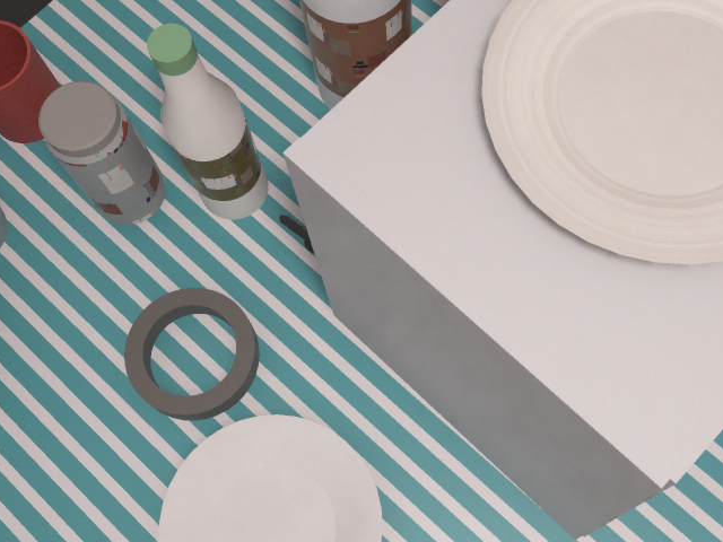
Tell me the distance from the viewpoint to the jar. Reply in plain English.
It's roughly 74.4 cm from the lens.
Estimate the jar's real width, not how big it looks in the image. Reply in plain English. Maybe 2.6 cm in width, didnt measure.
Around 6.1 cm, I'd say.
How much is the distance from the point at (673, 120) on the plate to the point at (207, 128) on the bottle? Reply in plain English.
Roughly 34 cm in a straight line.
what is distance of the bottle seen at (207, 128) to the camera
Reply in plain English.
Its depth is about 71.9 cm.
